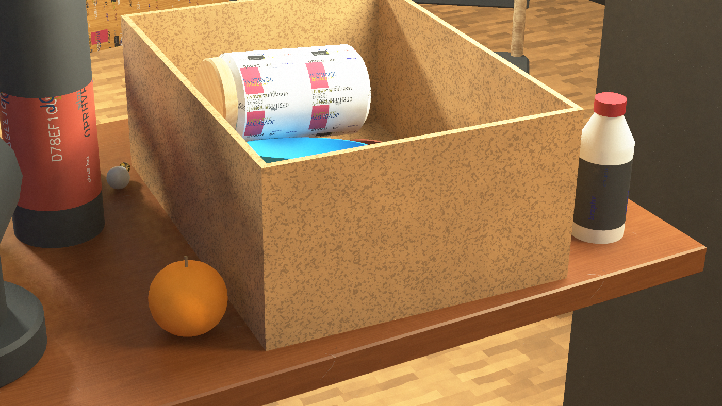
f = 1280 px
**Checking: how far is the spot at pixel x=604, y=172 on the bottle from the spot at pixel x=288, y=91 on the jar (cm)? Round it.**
About 31 cm apart.

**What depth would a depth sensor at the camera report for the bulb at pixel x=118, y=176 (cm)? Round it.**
Close to 133 cm.

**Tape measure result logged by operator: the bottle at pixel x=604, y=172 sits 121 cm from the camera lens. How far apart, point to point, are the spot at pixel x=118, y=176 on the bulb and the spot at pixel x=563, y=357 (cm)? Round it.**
Straight line: 154 cm.

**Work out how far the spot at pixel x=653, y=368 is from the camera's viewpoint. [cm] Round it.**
Depth: 188 cm.

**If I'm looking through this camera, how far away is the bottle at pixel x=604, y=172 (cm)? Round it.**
It's 121 cm, as stated.

